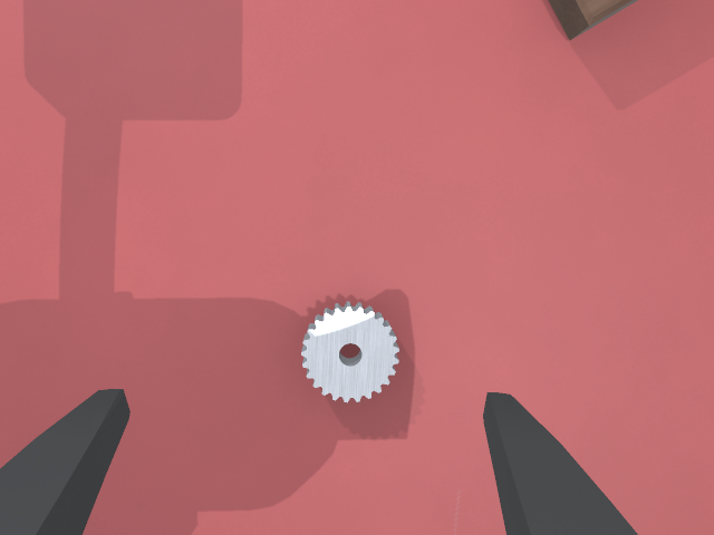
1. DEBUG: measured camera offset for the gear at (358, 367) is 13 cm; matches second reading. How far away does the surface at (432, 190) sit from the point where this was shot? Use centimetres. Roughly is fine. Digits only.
13
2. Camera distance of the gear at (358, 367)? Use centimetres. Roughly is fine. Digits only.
13
